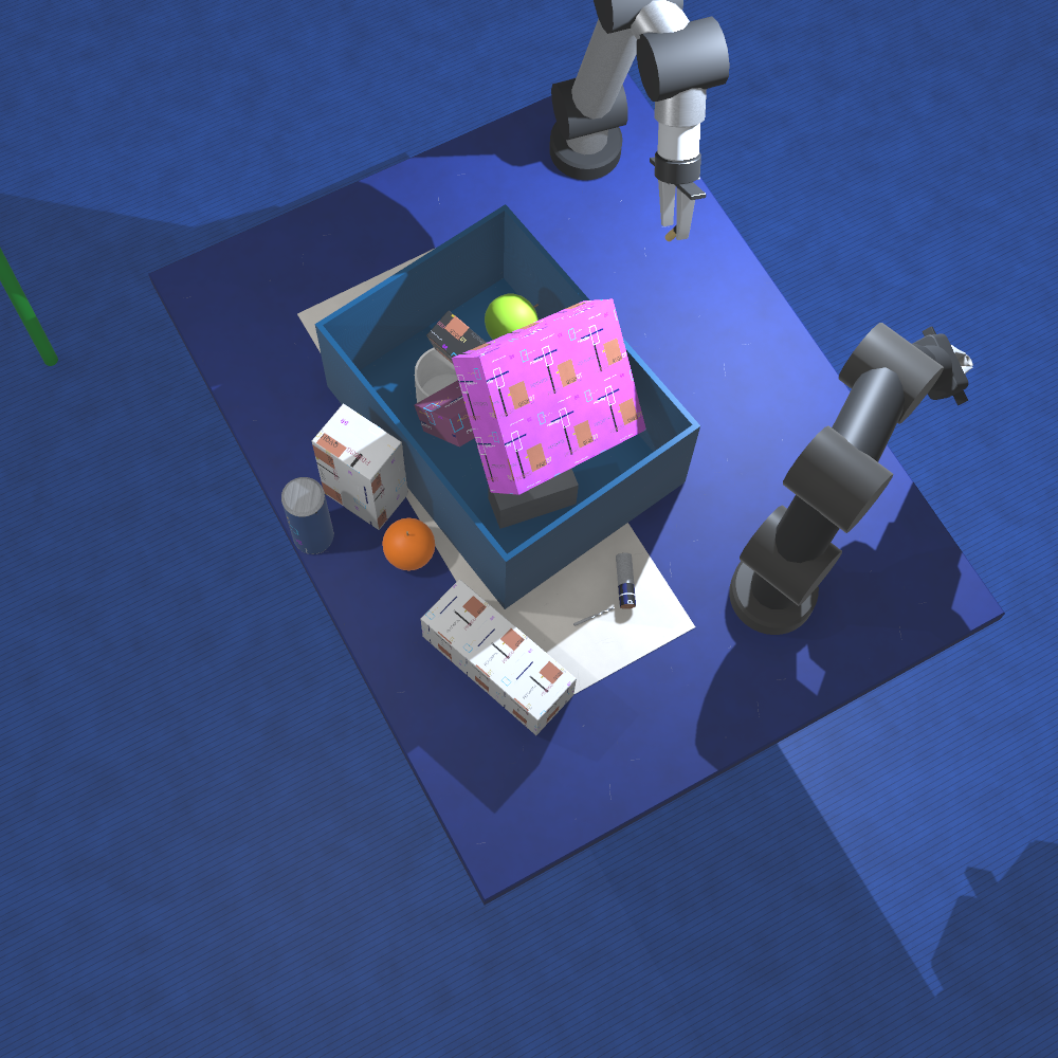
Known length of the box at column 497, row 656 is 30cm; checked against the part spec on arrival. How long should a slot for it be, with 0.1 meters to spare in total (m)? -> 0.4 meters
